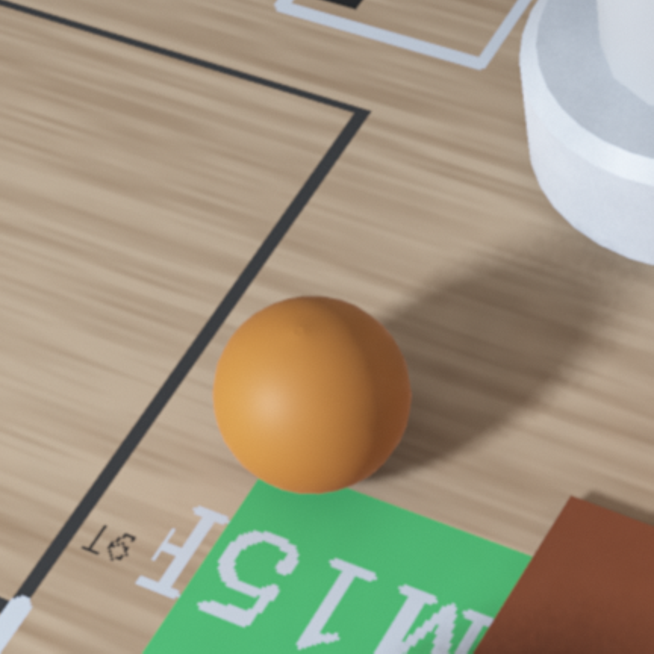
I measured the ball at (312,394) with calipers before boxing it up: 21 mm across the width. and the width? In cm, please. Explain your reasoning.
Actual span ≈ 2.1 cm (as stated)
Answer: 2.1 cm
